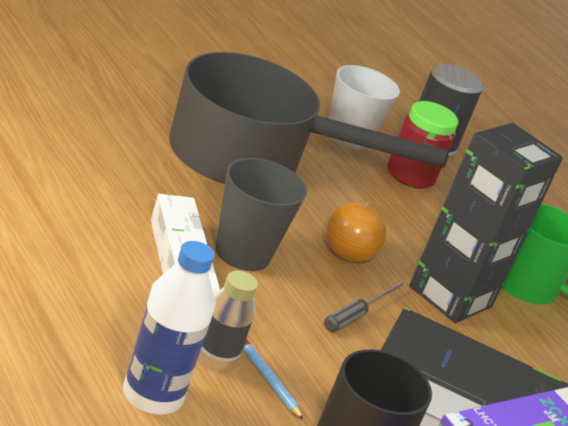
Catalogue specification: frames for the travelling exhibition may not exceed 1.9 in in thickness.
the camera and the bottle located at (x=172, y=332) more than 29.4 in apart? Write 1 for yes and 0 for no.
1
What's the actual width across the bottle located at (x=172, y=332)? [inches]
~2.3 in
